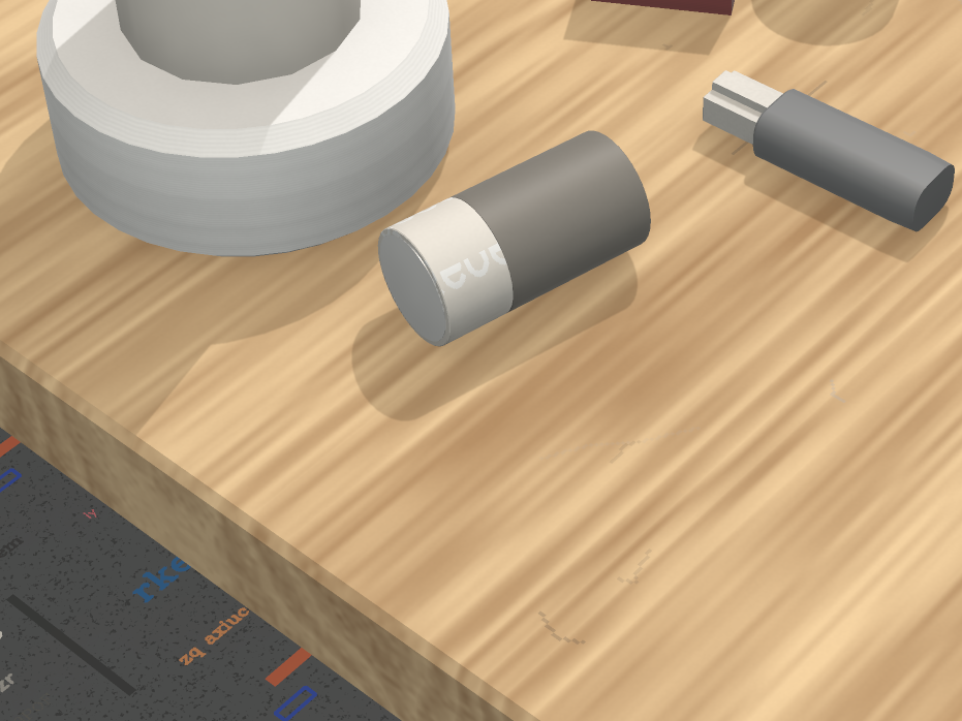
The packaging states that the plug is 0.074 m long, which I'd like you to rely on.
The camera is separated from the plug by 0.672 m.
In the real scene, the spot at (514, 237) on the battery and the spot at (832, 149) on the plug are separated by 0.099 m, point to point.
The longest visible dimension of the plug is 0.074 m.
